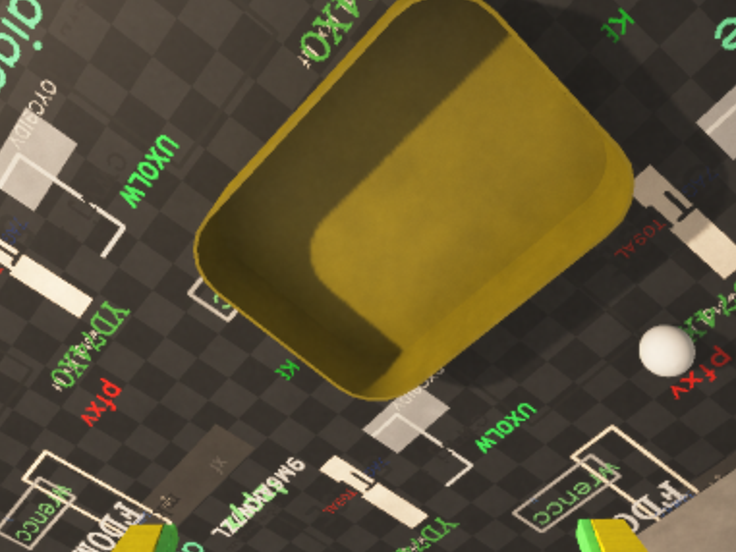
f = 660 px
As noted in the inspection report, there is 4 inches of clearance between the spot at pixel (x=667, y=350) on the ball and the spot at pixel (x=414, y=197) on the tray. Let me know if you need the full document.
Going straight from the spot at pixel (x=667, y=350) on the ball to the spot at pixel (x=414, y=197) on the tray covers 4 inches.
